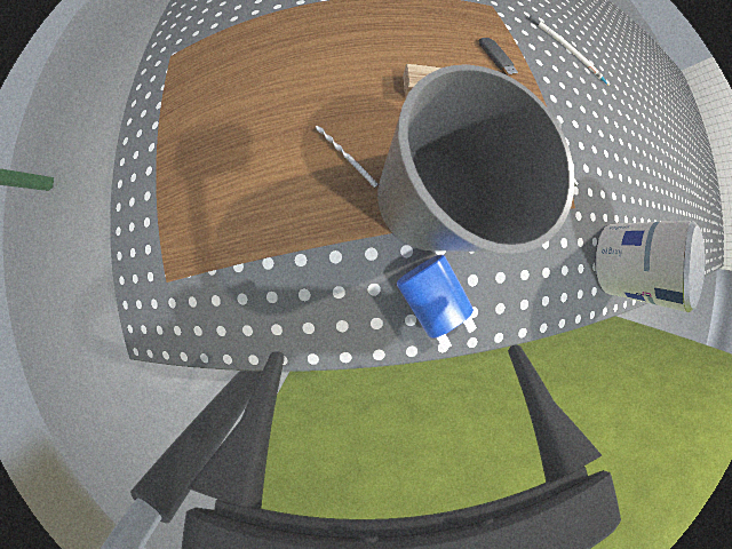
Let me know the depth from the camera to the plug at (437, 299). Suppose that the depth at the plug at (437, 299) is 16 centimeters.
16 centimeters

